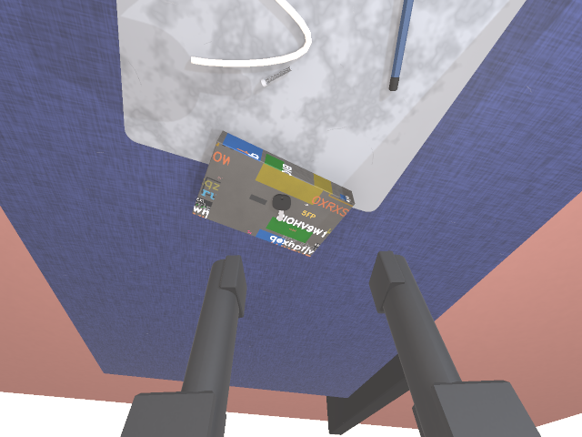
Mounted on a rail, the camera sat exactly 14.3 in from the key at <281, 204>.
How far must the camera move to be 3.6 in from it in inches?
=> 10.7 in
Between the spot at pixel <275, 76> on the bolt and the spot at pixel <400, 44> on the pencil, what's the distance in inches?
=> 5.1 in
